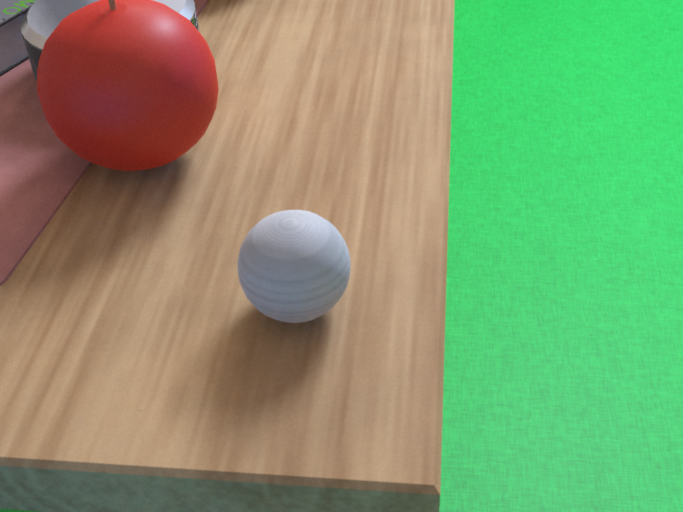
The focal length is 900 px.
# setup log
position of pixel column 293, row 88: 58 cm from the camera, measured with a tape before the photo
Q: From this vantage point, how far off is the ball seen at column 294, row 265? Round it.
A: 38 cm.
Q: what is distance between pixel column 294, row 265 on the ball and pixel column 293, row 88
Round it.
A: 23 cm.
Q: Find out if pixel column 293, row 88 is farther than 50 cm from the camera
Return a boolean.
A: True
